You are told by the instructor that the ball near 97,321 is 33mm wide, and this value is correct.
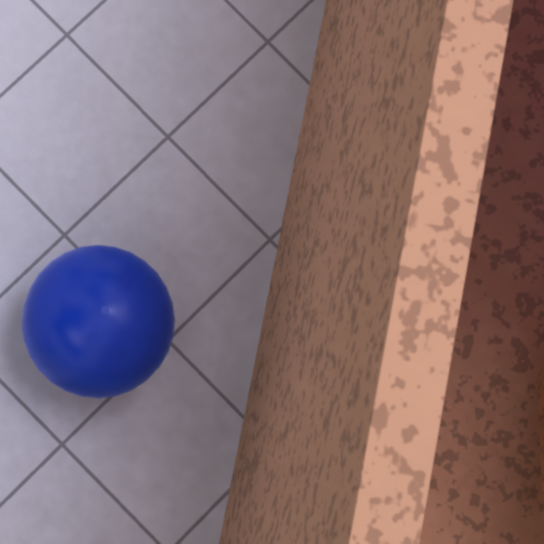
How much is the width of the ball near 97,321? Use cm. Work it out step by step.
Actual span = 3.3 cm, as given
Answer: 3.3 cm
